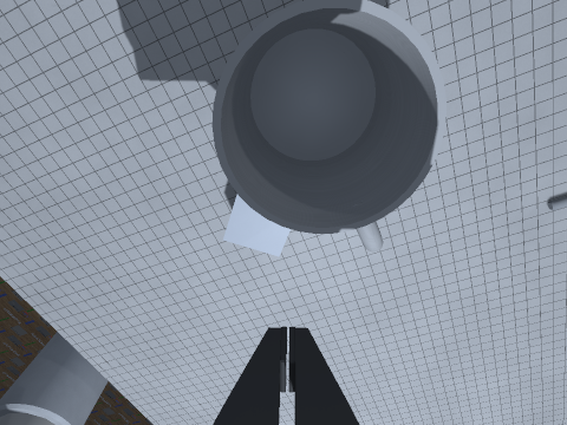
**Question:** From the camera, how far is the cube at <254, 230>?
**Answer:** approximately 7.6 inches

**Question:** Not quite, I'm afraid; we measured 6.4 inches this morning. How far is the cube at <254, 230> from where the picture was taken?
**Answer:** 6.4 inches

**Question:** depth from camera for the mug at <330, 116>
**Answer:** approximately 6.4 inches

